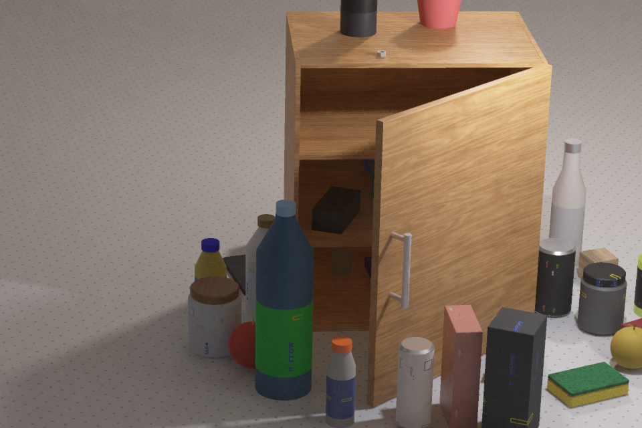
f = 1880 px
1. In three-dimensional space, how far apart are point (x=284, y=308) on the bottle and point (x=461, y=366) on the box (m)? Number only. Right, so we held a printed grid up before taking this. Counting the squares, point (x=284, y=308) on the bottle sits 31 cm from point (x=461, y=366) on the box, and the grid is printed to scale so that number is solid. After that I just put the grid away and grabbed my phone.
0.31
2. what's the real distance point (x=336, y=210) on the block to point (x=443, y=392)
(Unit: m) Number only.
0.43
